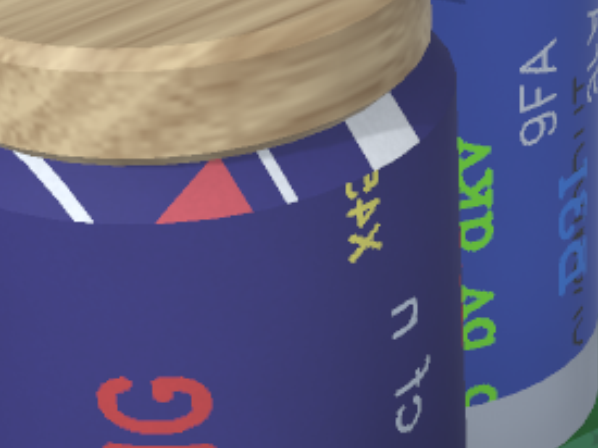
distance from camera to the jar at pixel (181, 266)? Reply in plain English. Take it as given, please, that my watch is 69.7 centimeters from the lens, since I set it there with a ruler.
26.2 centimeters, roughly.
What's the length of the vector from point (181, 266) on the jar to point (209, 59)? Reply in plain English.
My estimate is 2.5 centimeters.
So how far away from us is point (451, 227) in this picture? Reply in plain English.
It's about 28.8 centimeters away.
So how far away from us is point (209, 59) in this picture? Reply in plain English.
The camera is 25.3 centimeters from point (209, 59).
